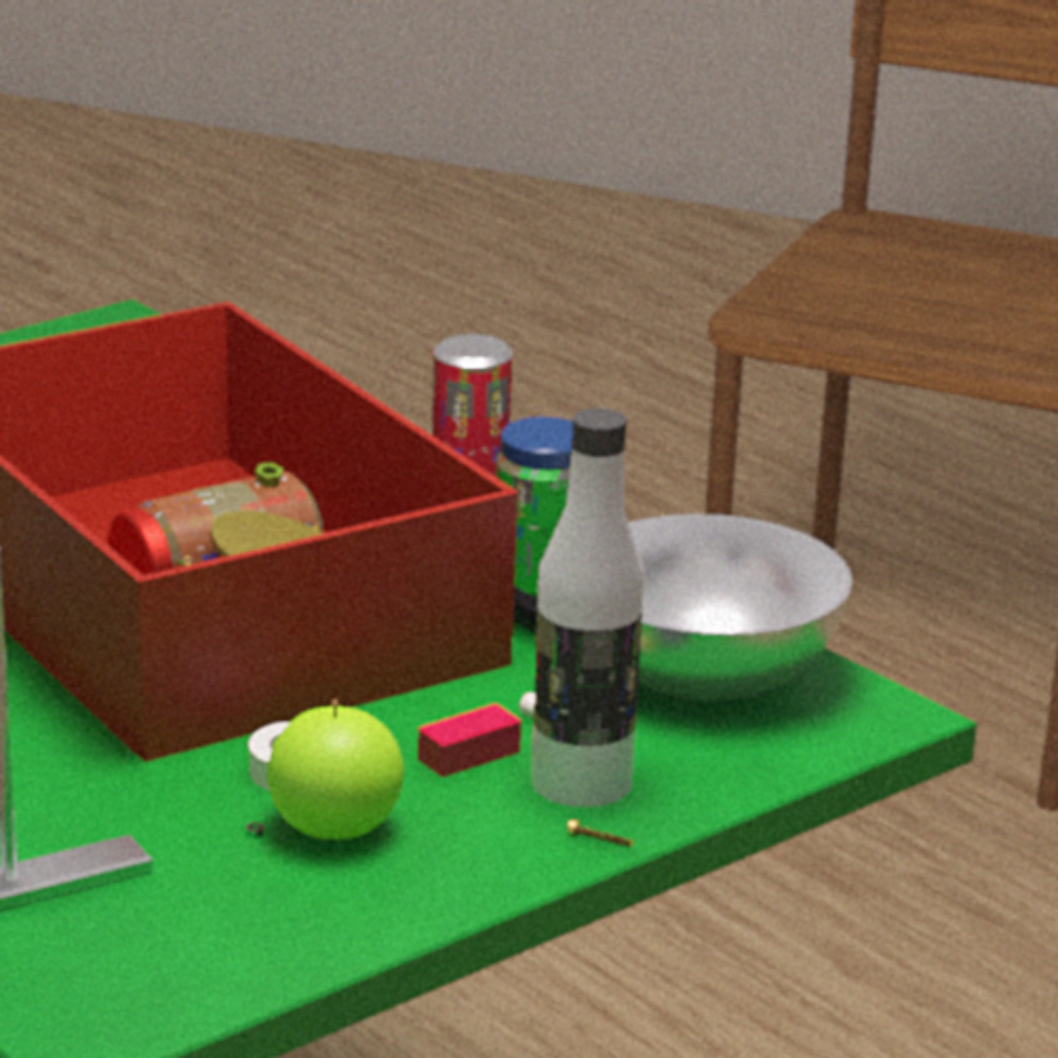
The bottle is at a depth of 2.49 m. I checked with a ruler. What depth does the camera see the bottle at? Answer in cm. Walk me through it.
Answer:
Distance from the camera = 249.0 cm (from the question)
There's nothing to calculate: the depth is 249.0 cm.
